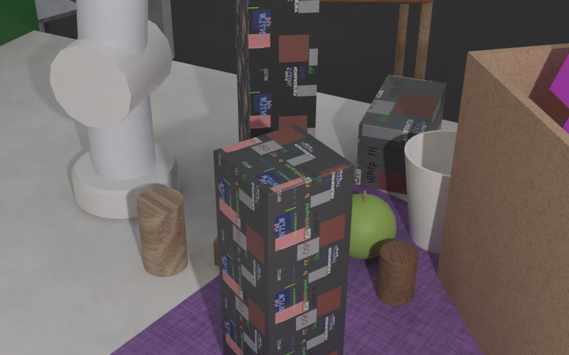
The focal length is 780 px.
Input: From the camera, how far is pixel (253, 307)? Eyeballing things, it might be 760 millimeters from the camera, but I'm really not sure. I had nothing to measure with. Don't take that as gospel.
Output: About 538 millimeters
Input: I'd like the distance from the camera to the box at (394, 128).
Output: About 794 millimeters
